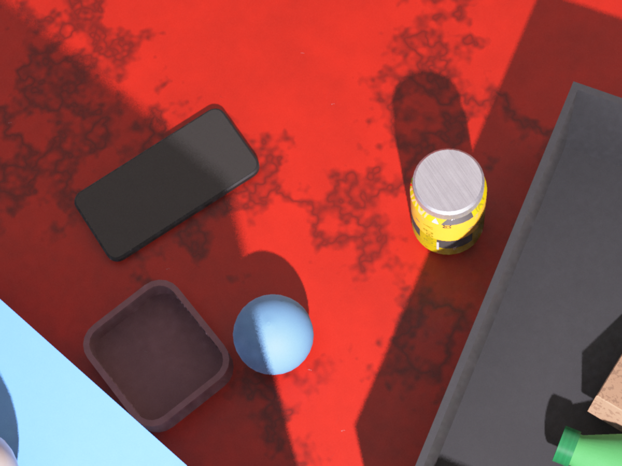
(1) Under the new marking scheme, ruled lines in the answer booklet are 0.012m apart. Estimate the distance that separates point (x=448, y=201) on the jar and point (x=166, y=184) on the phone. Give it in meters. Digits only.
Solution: 0.27
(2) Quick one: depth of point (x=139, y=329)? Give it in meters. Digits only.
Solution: 1.175
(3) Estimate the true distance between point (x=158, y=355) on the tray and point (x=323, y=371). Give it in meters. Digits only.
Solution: 0.142
